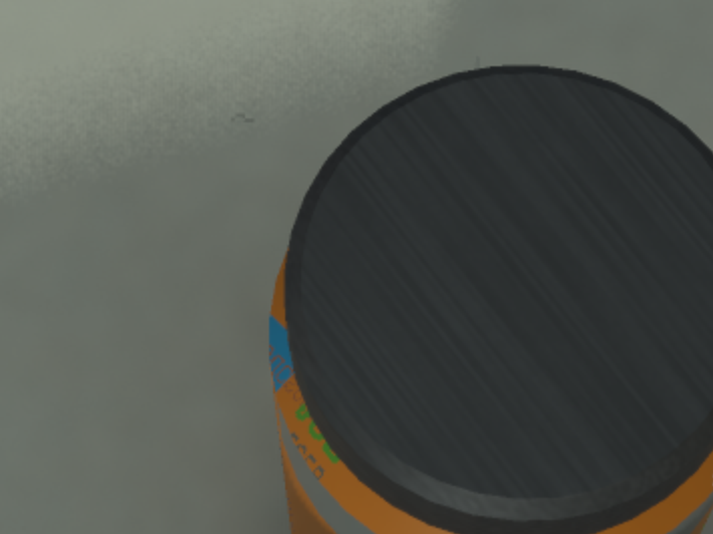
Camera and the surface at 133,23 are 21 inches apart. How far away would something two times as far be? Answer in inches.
42 inches

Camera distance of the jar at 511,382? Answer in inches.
14 inches

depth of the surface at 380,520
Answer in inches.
14.6 inches

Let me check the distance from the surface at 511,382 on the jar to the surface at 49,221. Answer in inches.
7.3 inches

